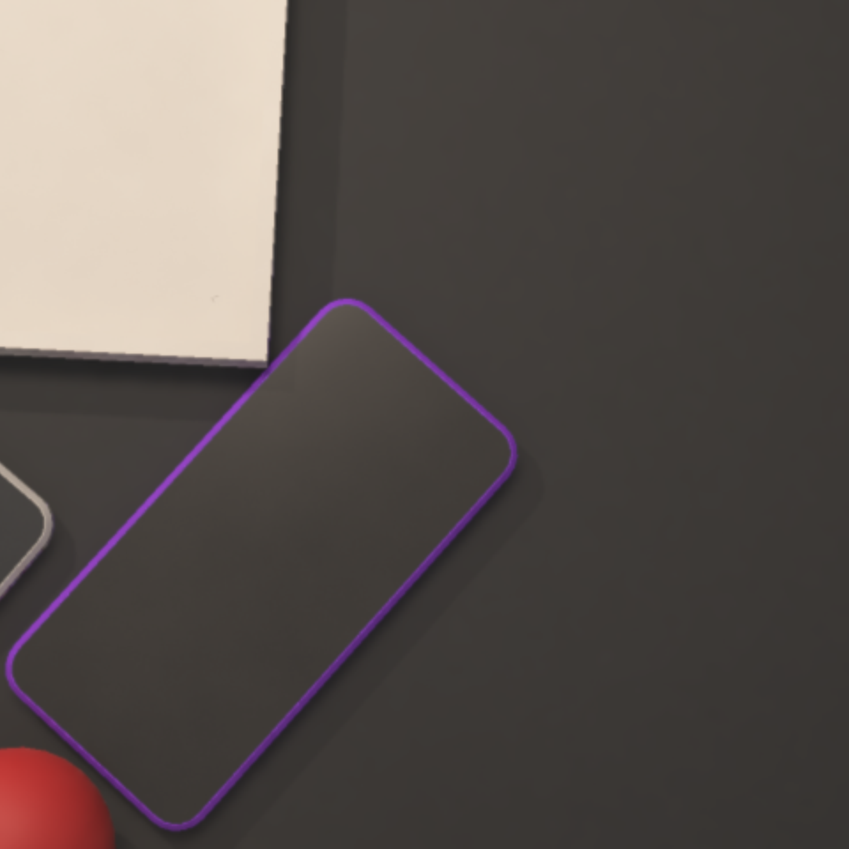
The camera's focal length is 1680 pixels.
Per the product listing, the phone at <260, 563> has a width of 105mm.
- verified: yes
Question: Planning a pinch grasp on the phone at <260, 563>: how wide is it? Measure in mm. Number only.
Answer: 105

